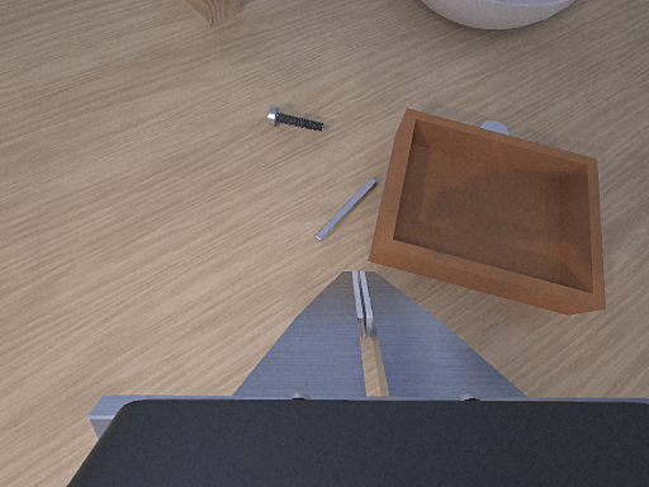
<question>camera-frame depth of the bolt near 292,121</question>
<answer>25.4 centimeters</answer>
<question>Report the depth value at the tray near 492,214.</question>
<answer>24.9 centimeters</answer>
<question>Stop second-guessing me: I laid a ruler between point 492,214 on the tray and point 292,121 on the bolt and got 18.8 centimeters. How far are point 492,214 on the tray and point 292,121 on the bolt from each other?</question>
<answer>18.8 centimeters</answer>
